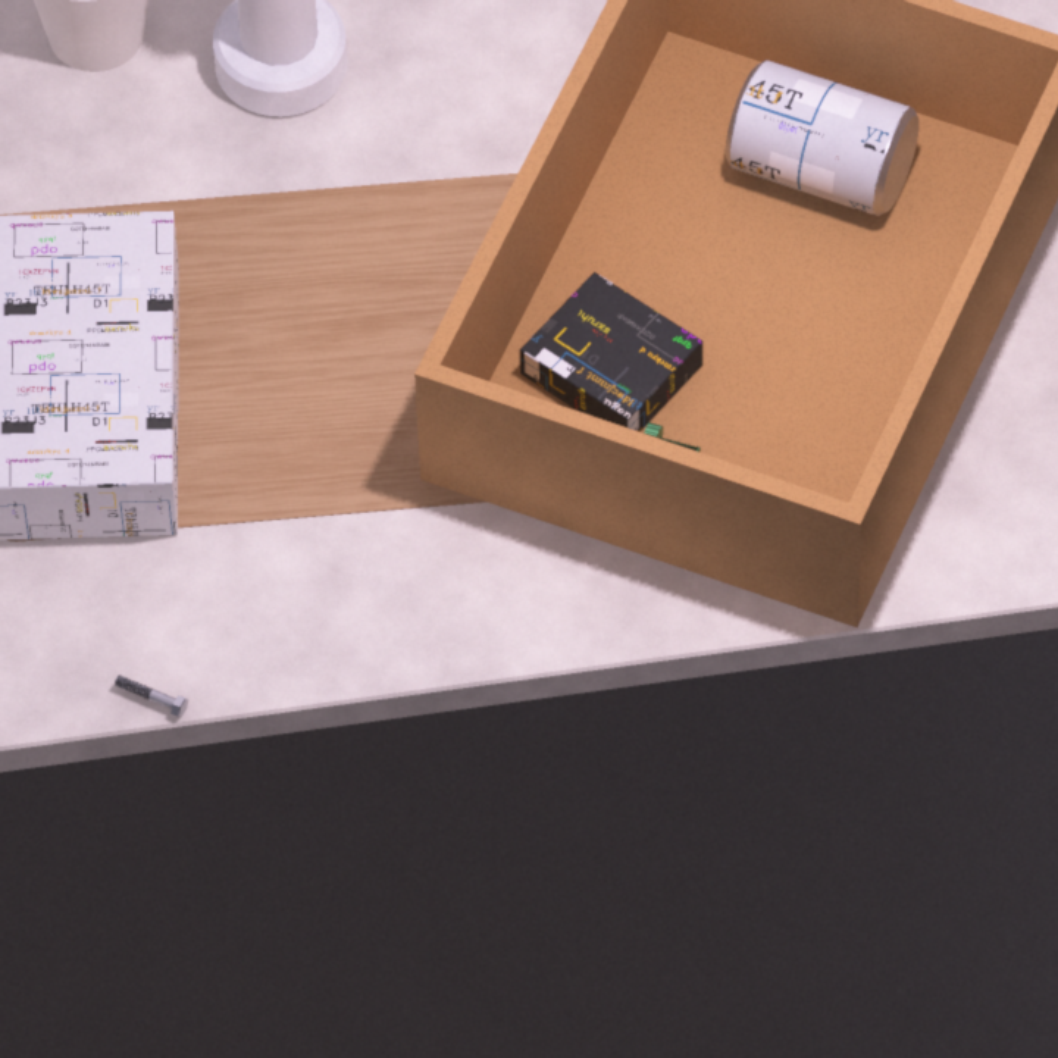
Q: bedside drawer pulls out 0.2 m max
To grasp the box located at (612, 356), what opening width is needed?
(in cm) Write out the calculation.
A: Distance ≈ 502.6 cm
Edges: (550, 318), (672, 397)
Size in the image = sqrt((672 - 550)^2 + (397 - 318)^2) = 145 px
Focal length ≈ 7830 px
Physical size = distance * size in the image / focal length = 502.6 * 145 / 7830 = 9.3 cm
